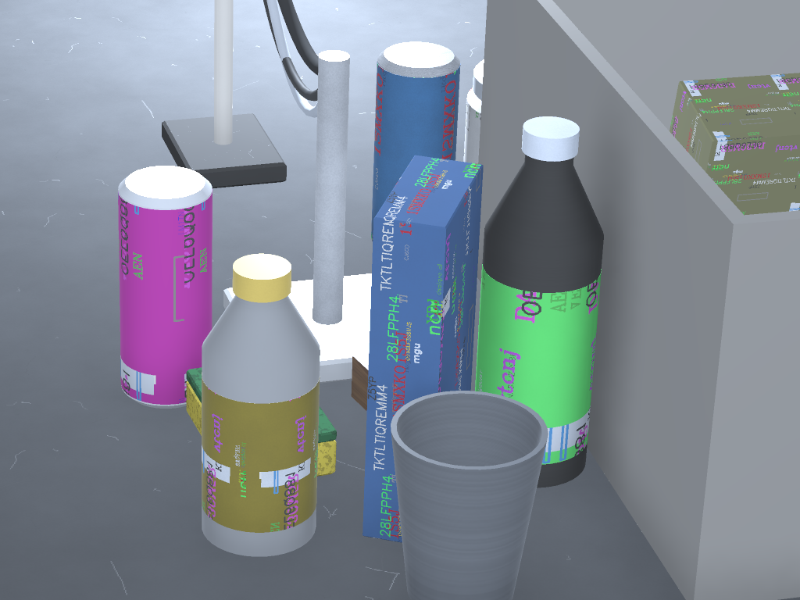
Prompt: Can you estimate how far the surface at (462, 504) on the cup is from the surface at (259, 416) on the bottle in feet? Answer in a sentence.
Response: It comes to 0.4 feet.

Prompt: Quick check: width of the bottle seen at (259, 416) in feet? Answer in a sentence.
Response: It's about 0.2 feet across.

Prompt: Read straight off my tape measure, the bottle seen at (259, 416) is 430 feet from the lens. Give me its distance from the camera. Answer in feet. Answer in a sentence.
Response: Roughly 4.3 feet. The 430 feet figure must have the wrong number or unit.

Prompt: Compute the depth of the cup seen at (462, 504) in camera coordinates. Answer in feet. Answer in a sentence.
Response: The cup seen at (462, 504) sits about 4.1 feet away.

